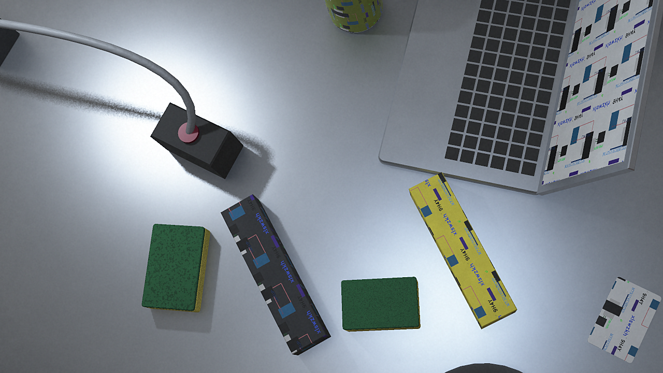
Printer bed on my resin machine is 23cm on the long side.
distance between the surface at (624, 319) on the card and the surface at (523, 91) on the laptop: 30.1cm
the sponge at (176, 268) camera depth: 98.1cm
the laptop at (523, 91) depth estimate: 98cm
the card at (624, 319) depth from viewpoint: 90.6cm
